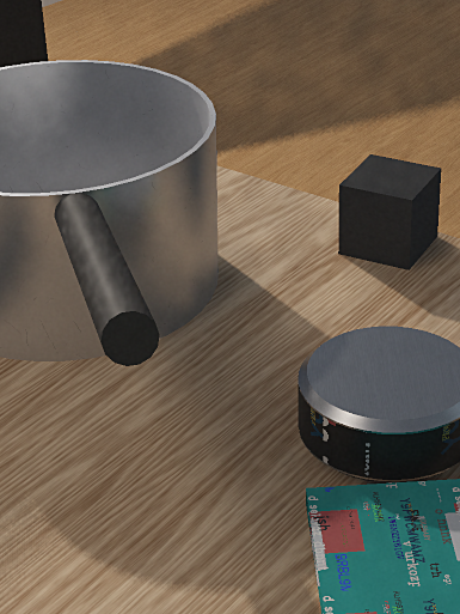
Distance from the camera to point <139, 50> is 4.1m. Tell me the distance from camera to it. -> 4.1m
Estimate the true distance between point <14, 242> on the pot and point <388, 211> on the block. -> 0.263m
